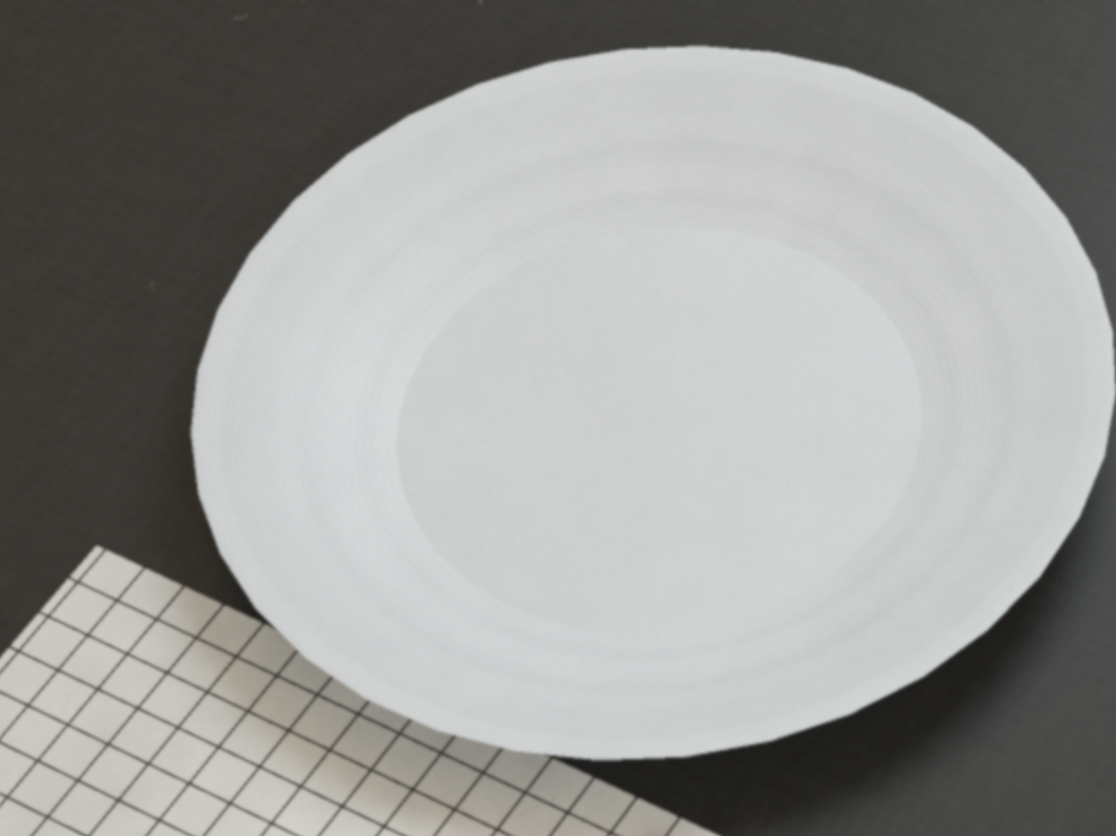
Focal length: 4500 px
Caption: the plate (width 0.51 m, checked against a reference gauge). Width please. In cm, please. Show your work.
True size = 51.0 cm (given)
Answer: 51.0 cm
